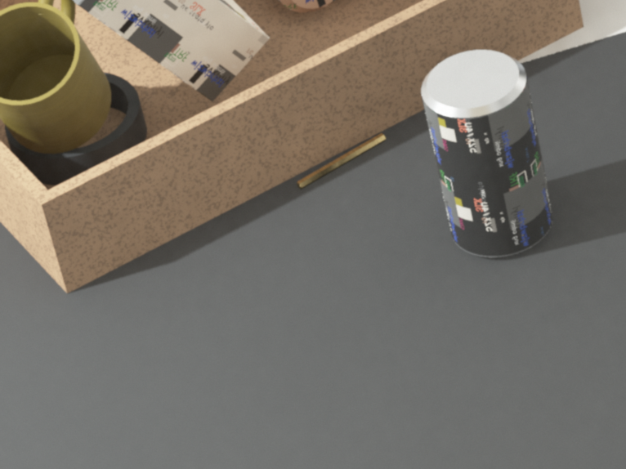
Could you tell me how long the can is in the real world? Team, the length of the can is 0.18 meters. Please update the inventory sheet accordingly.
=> 0.18 meters
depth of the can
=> Roughly 3.48 meters
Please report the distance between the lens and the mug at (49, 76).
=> Roughly 3.73 meters
